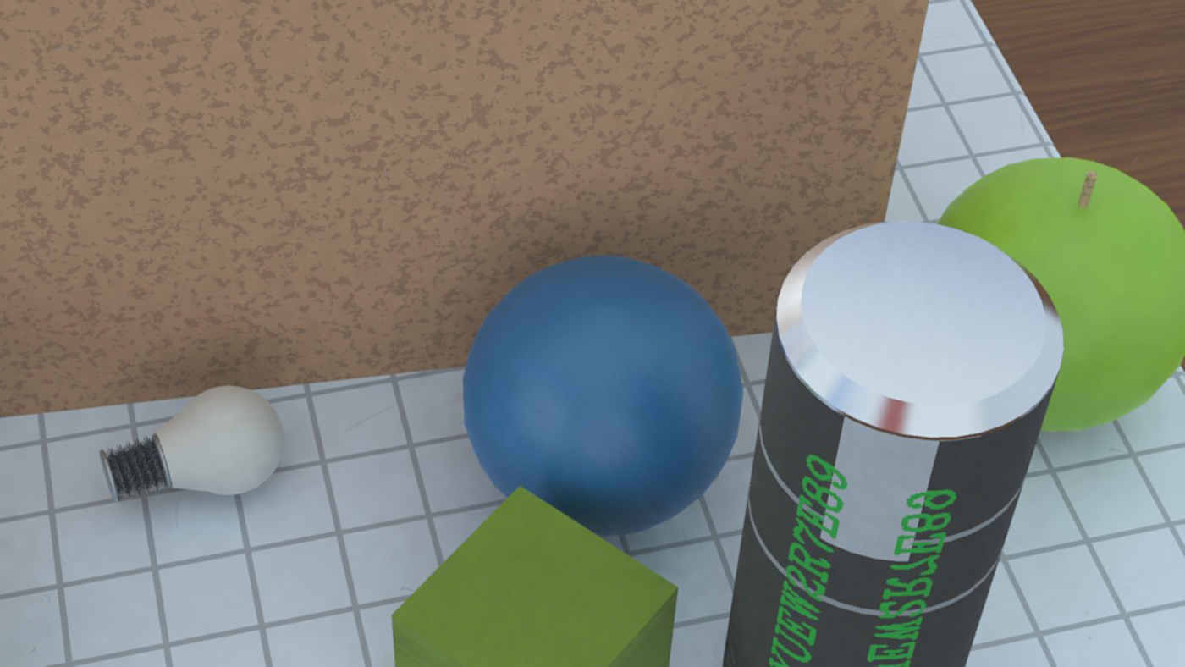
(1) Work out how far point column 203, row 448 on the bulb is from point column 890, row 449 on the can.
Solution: Around 192 millimeters
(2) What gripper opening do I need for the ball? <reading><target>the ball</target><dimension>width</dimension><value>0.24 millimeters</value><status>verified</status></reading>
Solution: I think there's been a mix-up: it looks like 65 millimeters, not 0.24 millimeters.
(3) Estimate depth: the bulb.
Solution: Around 496 millimeters
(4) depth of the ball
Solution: Around 463 millimeters
